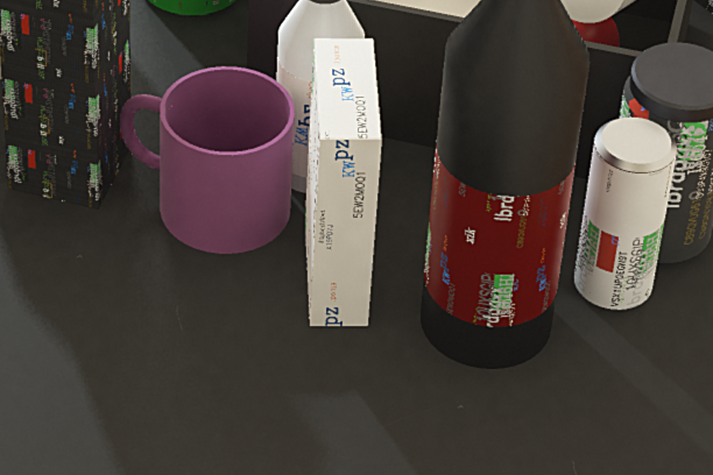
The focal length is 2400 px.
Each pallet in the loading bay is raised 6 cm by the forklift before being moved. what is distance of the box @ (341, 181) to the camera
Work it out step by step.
True size ≈ 19.3 cm
Edges: (336, 325), (350, 39)
Size in the image = √((350 - 336)² + (325 - 39)²) = 286 px
Depth = focal length × true size / size in the image = 2400 × 19.3 / 286 = 162.0 cm
